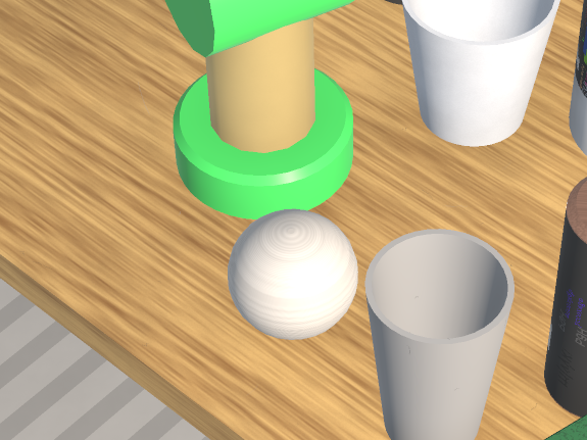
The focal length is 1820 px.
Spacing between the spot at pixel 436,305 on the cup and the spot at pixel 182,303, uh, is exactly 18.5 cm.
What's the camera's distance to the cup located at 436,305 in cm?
108.4
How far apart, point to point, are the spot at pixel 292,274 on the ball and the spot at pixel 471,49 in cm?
20
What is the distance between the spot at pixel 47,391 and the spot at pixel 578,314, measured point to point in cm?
132.2
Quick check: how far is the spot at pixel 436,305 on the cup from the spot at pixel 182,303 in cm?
18.5
